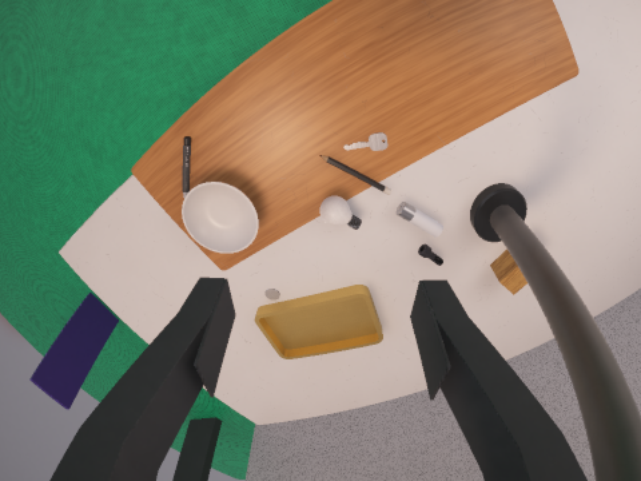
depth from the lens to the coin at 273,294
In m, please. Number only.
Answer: 0.53
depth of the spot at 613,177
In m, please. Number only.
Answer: 0.36
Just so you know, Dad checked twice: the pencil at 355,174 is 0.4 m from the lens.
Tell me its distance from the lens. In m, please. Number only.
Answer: 0.4
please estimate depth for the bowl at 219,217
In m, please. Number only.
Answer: 0.45
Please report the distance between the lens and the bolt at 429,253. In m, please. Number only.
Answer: 0.45
